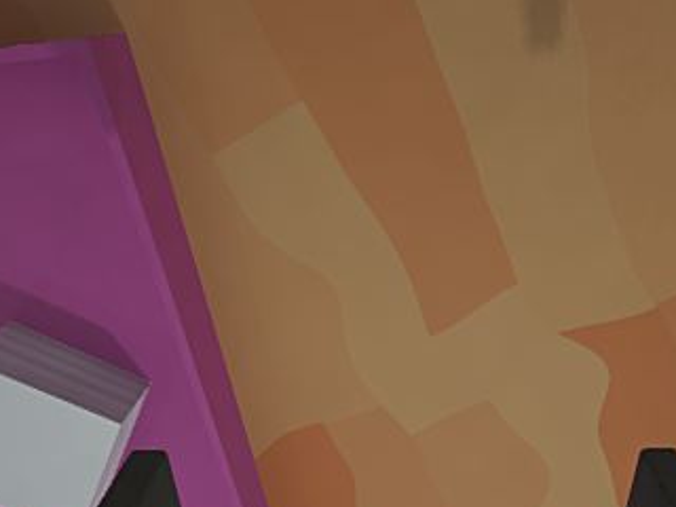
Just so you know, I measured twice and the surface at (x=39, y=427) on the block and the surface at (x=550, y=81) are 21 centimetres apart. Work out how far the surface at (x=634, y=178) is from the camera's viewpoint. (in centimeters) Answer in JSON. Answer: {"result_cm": 19}
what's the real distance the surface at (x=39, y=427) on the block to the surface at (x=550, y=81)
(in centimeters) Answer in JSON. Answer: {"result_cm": 21}
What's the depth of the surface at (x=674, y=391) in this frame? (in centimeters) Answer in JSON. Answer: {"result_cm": 22}
